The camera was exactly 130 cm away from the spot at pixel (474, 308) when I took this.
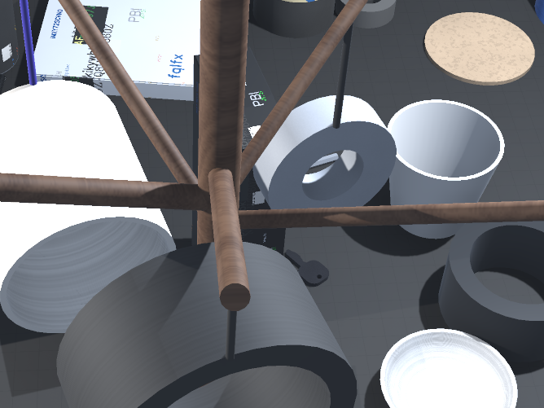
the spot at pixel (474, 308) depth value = 130 cm
